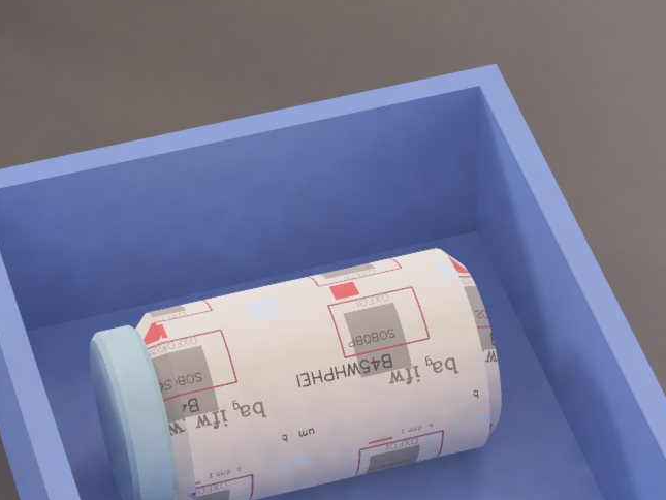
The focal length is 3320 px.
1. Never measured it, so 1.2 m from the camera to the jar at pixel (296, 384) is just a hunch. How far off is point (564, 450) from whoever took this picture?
1.151 m.
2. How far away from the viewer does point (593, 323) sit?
1.1 m.
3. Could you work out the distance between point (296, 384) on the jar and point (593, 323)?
0.1 m.
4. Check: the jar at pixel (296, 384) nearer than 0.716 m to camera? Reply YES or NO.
NO.
